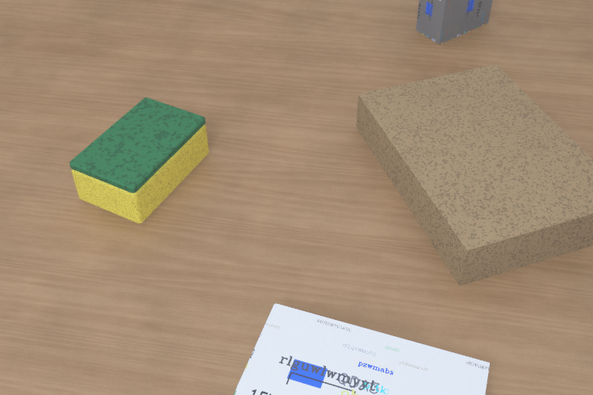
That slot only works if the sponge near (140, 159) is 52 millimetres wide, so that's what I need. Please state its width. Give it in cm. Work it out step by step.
Distance from the camera: about 50.4 cm
Edges: (110, 127), (174, 188)
Size in pixels = sqrt((174 - 110)^2 + (188 - 127)^2) = 88 px
Focal length: about 710 px
Actual size = distance from the camera * size in pixels / focal length = 50.4 * 88 / 710 = 6.2 cm
